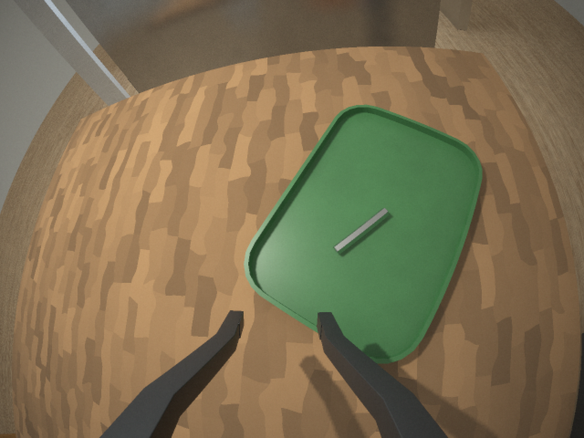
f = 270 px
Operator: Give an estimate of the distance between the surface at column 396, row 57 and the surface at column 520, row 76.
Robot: about 203.5cm
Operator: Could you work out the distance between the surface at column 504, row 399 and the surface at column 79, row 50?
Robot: about 267.9cm
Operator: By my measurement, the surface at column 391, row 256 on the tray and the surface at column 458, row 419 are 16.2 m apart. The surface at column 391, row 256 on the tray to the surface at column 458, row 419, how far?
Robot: About 16.2cm, going by the photo. Is 16.2 m a typo?
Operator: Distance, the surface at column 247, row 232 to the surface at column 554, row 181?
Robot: about 169.6cm
